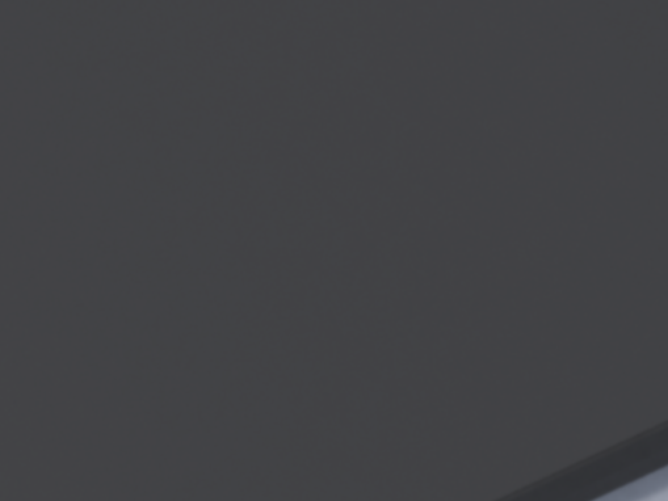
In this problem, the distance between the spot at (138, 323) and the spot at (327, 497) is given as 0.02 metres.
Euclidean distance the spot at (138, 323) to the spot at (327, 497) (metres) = 0.02
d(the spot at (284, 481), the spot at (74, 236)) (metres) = 0.026
